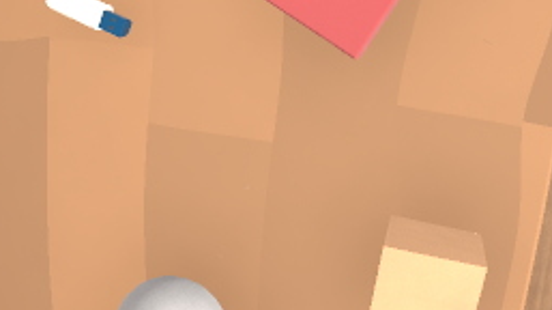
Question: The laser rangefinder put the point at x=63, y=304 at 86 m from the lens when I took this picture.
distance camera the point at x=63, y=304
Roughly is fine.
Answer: That 86 m doesn't fit this picture. I'd estimate 0.32 m.

